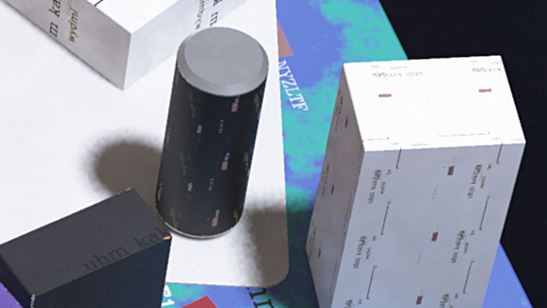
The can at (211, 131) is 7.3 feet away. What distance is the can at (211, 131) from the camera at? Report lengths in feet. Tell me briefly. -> Based on your figure, 7.3 feet.
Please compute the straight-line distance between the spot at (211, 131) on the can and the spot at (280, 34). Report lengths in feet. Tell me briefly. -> I get 0.7 feet.
